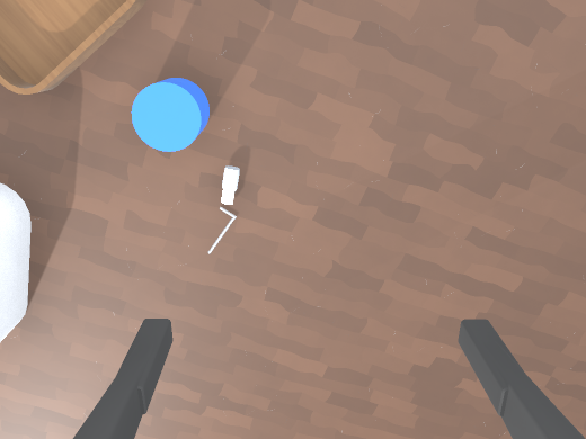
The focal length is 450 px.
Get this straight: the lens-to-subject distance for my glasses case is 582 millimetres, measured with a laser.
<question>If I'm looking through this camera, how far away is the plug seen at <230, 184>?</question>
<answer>Around 435 millimetres.</answer>
